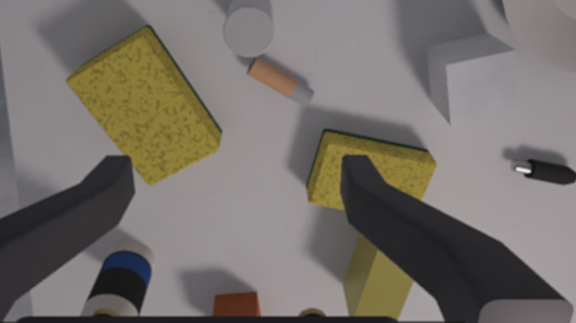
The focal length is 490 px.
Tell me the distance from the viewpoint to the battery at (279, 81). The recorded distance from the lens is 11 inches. 11 inches
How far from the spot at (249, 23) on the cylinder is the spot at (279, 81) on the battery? 2.2 inches
